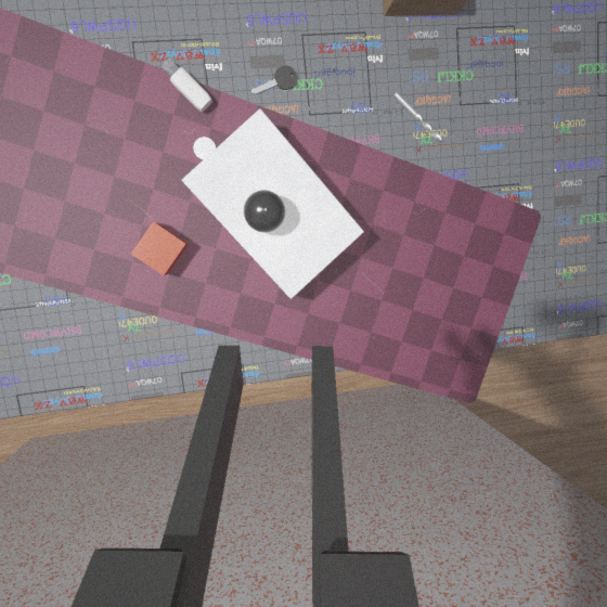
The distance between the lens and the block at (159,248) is 16.9 in.
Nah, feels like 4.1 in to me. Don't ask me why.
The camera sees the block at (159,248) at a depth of 16.9 in.
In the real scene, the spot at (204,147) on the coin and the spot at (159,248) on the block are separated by 4.6 in, point to point.
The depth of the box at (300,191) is 16.4 in.
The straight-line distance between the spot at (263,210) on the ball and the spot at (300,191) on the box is 2.4 in.
